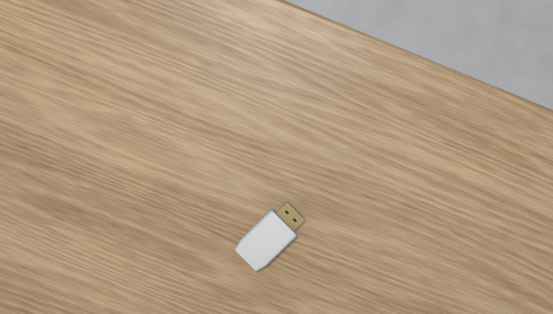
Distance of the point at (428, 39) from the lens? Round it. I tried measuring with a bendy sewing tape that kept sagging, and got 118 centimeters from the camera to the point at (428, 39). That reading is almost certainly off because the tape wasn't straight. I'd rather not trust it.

110 centimeters

